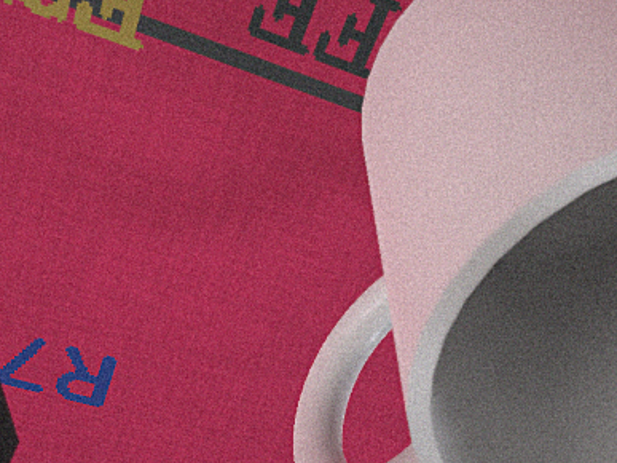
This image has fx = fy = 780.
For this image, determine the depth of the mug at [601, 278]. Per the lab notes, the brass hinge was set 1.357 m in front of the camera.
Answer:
0.17 m, roughly.
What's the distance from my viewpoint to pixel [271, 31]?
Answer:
Around 0.157 m.
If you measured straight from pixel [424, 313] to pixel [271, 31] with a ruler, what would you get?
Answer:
Around 0.084 m, point to point.
